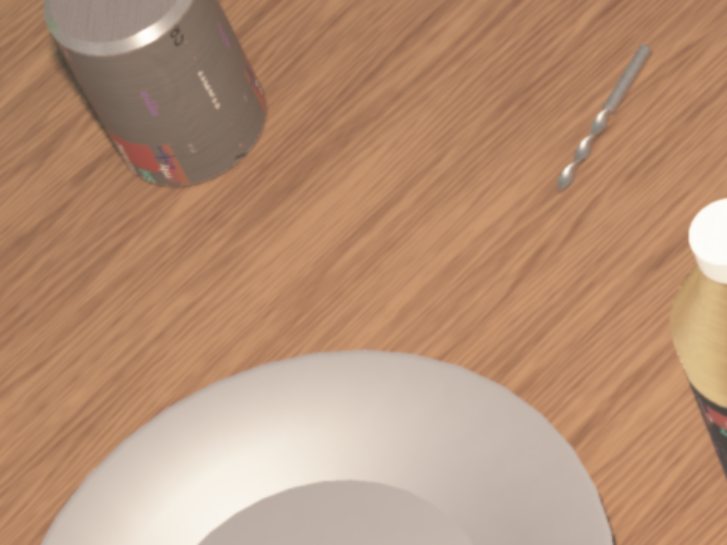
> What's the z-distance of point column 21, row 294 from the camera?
1.67 m
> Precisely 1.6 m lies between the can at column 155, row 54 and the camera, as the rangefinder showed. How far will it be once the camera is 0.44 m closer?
1.16 m
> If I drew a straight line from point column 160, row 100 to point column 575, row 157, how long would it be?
0.19 m
